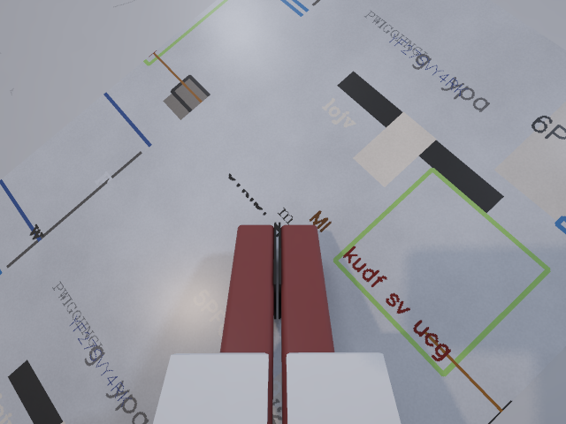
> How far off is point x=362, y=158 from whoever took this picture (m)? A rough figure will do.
0.15 m.
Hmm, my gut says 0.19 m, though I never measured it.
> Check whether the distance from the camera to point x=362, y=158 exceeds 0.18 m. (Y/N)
N.
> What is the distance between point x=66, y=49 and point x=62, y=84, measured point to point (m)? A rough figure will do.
0.02 m.
